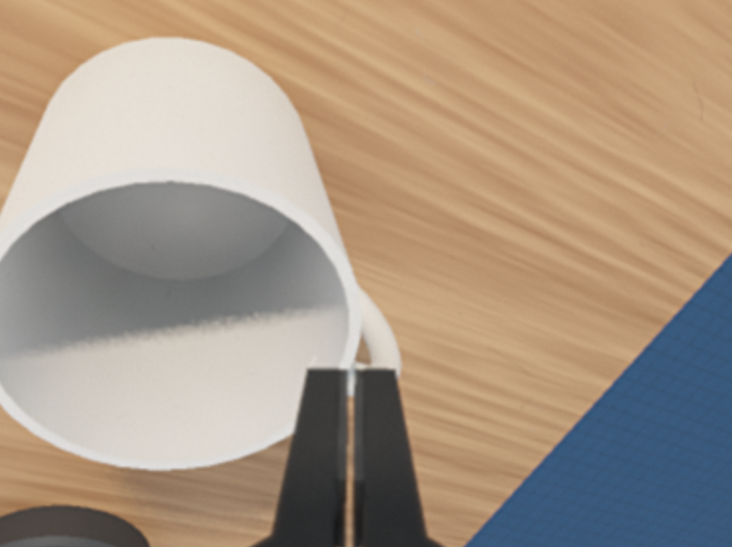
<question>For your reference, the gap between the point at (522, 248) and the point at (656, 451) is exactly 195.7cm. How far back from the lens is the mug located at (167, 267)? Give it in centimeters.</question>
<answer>26cm</answer>
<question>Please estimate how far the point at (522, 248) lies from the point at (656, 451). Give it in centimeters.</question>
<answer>195.7cm</answer>
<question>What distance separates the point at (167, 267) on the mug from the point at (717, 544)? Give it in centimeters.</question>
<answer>263.9cm</answer>
